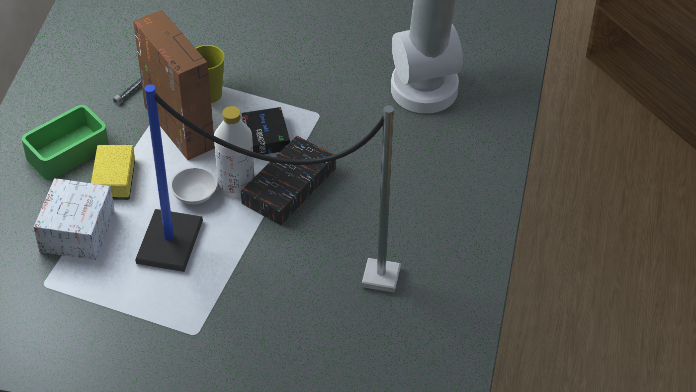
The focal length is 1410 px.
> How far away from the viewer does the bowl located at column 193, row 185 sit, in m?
~2.51 metres
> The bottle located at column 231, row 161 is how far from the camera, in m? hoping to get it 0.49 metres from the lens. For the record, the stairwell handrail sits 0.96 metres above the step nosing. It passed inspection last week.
~2.42 metres
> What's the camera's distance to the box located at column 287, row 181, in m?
~2.48 metres
